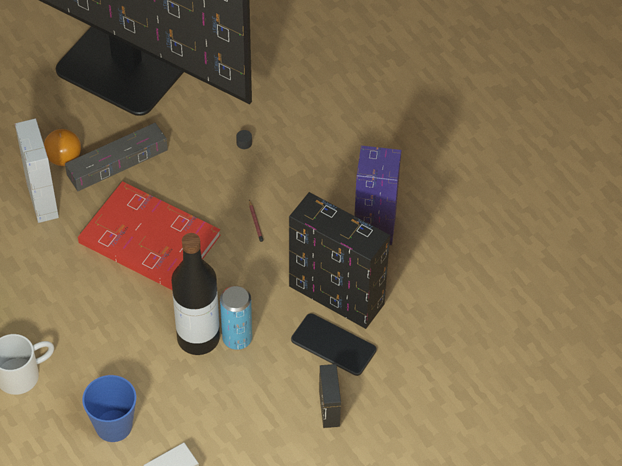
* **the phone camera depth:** 3.17 metres.
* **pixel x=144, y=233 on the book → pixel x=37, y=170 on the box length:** 0.23 metres.
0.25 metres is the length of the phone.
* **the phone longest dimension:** 0.25 metres.
